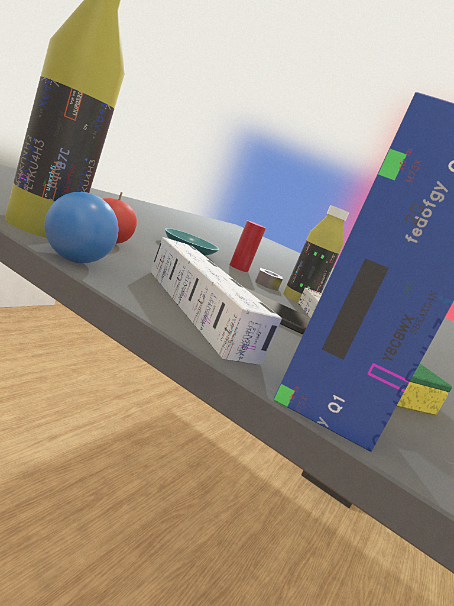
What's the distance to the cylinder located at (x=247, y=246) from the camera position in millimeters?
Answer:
approximately 719 mm
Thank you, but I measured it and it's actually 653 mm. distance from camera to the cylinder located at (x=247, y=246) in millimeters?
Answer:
653 mm
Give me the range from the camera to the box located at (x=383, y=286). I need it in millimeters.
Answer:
approximately 238 mm
